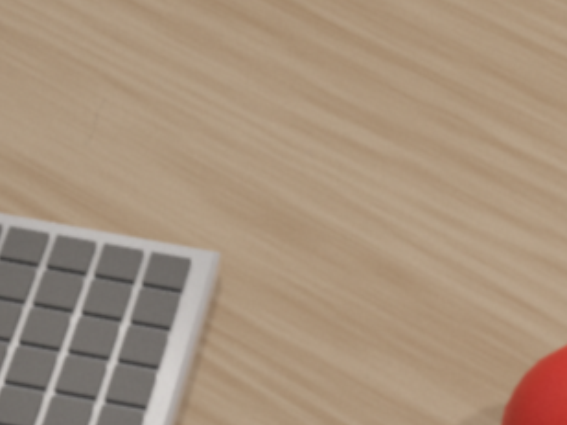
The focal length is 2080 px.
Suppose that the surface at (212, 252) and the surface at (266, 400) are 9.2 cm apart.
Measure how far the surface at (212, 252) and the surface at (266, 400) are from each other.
The stated value is 9.2 cm.

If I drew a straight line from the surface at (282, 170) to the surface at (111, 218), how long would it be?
I get 10.5 cm.

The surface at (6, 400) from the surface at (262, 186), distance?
Straight line: 21.8 cm.

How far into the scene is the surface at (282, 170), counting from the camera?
121.3 cm from the camera.

